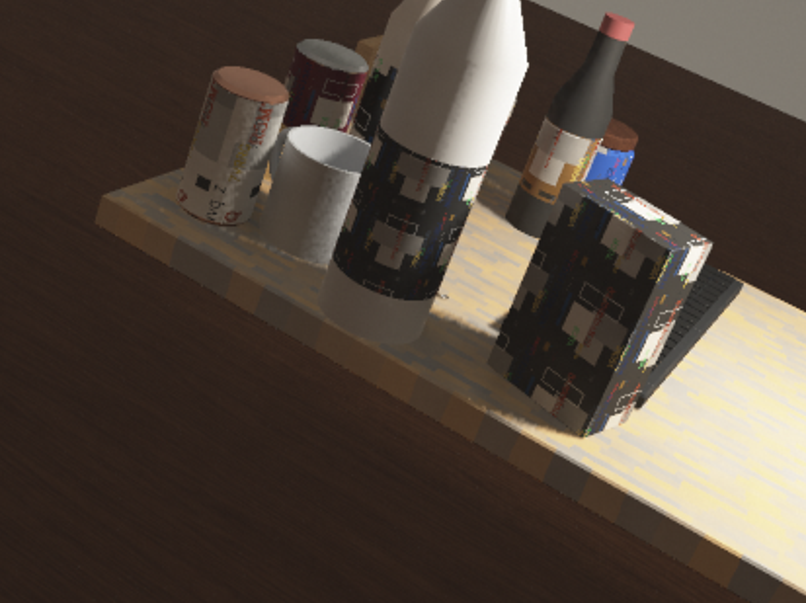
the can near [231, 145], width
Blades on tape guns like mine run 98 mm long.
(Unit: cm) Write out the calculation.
Depth ≈ 102.6 cm
Edges: (195, 134), (267, 158)
Span in pixels = sqrt((267 - 195)^2 + (158 - 134)^2) = 76 px
Focal length ≈ 1250 px
True span = depth * span in pixels / focal length = 102.6 * 76 / 1250 = 6.2 cm
